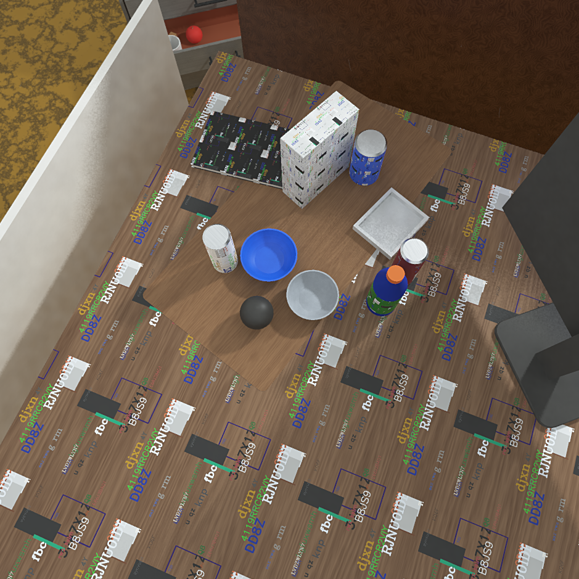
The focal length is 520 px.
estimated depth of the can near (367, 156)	103.8 cm.
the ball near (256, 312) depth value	99.2 cm.
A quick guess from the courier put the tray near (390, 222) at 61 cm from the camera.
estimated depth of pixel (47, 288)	121.2 cm.
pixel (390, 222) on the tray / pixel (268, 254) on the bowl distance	27.3 cm.
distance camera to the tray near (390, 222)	111.7 cm.
